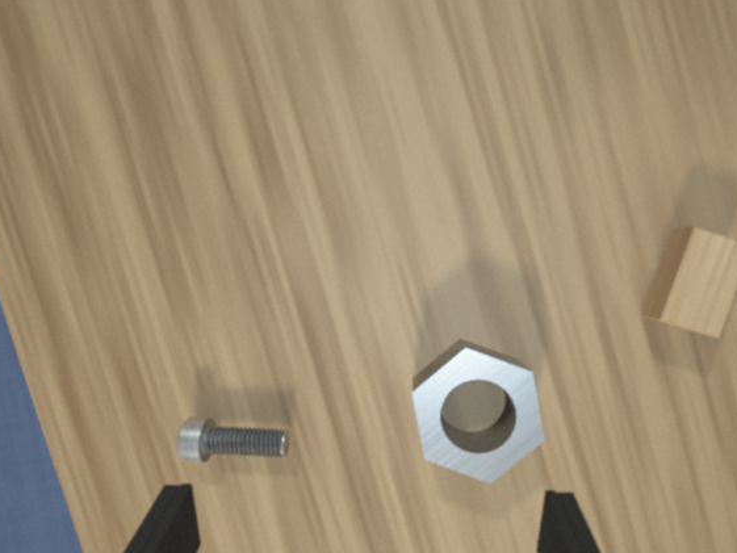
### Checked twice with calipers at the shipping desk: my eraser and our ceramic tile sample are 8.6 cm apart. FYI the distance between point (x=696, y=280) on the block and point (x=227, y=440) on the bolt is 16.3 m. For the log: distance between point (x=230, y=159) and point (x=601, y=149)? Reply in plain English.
About 12.9 cm.

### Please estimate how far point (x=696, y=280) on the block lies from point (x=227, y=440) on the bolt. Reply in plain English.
I think there's been a mix-up: it looks like 16.3 cm, not 16.3 m.

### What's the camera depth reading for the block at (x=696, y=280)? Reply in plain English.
About 15.4 cm.

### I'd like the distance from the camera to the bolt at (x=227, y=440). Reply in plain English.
I'd estimate 17.4 cm.

